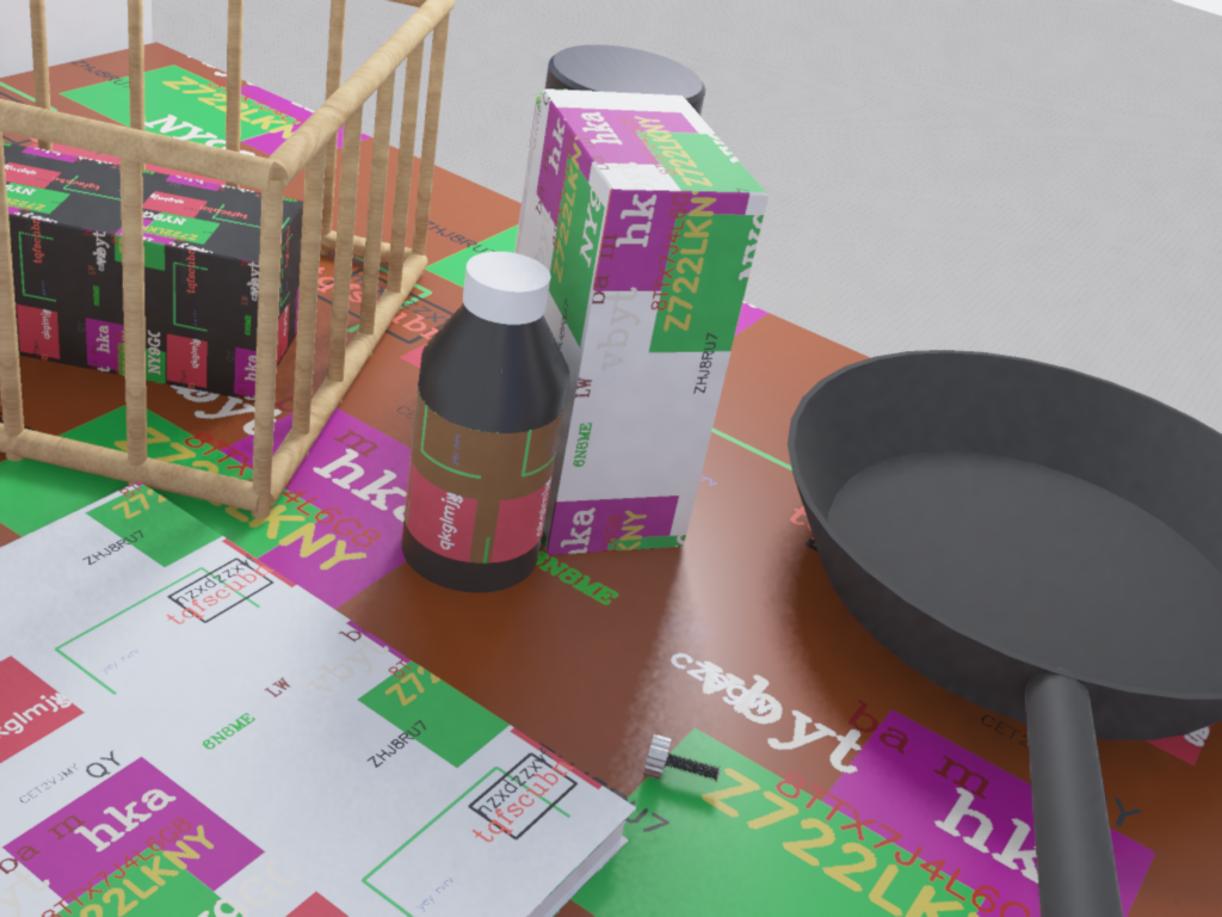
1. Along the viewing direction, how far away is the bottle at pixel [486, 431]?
520 mm
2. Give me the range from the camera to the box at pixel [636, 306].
530 mm
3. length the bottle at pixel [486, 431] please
133 mm
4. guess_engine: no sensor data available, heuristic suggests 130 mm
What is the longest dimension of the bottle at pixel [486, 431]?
133 mm
